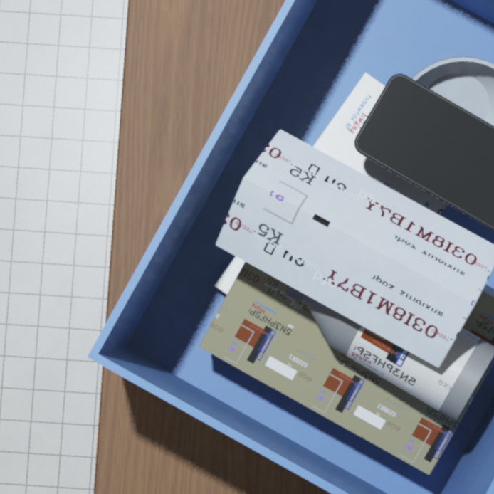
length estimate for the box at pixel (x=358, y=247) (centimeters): 19
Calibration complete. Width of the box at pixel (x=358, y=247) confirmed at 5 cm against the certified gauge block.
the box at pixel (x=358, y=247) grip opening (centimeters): 5
